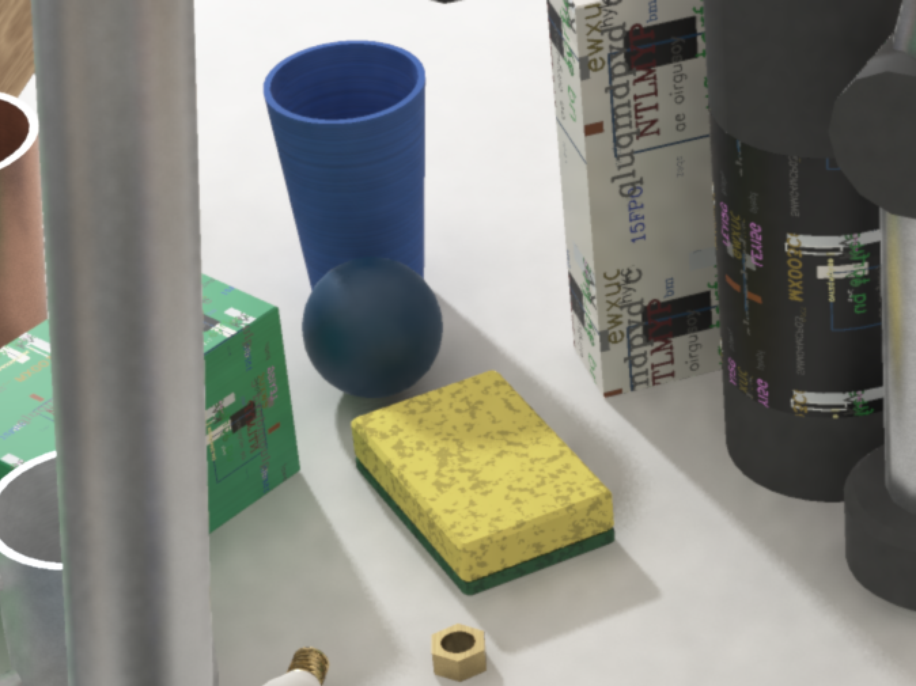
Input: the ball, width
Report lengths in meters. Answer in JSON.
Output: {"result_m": 0.06}
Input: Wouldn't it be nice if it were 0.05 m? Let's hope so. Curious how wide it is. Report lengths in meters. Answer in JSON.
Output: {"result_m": 0.06}
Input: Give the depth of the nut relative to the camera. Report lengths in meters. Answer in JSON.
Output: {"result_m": 1.38}
